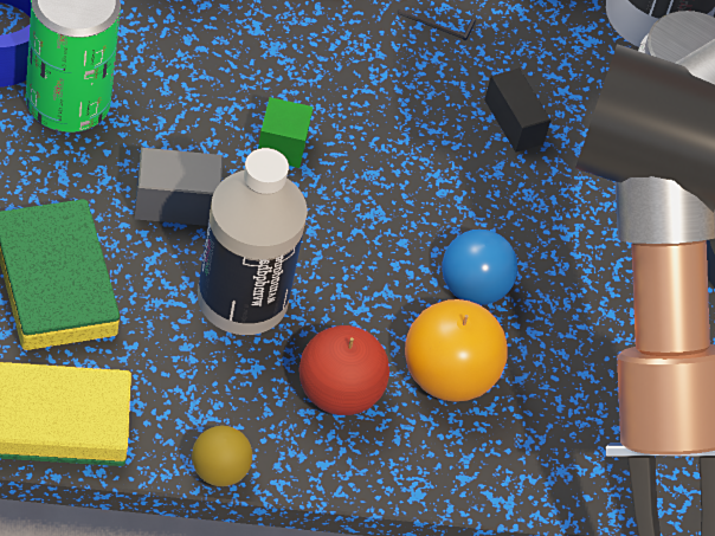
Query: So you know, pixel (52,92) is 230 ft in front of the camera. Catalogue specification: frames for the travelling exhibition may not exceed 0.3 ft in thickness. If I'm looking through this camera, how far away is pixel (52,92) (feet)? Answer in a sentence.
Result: About 6.6 ft, going by the photo. Is 230 ft a typo?
